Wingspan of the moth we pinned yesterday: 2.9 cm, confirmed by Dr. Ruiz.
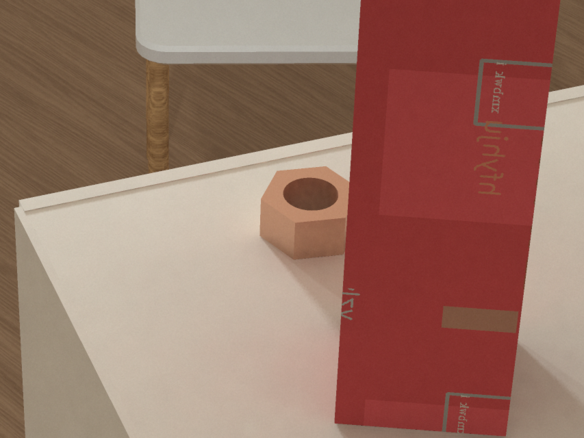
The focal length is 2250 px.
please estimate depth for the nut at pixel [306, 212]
~96.9 cm.
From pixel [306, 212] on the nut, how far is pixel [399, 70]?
~18.9 cm.
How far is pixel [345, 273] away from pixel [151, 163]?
~225.2 cm.
